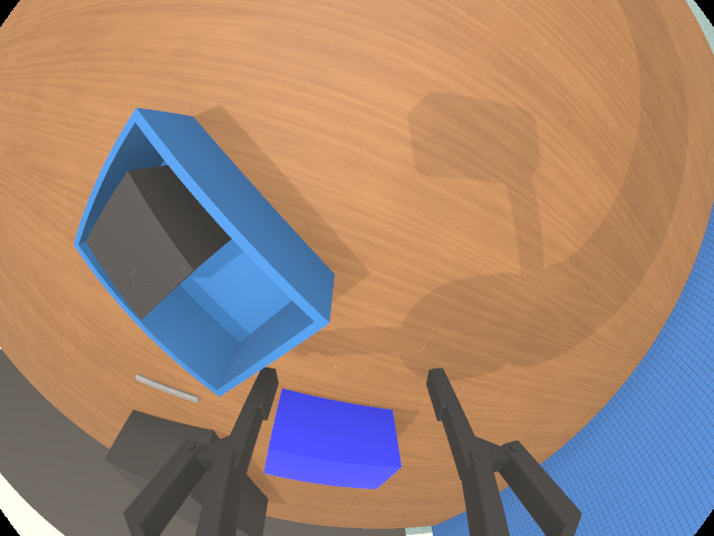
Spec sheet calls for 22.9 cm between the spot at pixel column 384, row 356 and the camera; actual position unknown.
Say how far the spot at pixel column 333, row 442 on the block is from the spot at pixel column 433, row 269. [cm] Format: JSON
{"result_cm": 11.7}
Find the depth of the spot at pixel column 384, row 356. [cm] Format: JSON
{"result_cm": 15.4}
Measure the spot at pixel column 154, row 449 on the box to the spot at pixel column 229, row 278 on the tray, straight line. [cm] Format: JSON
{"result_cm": 20}
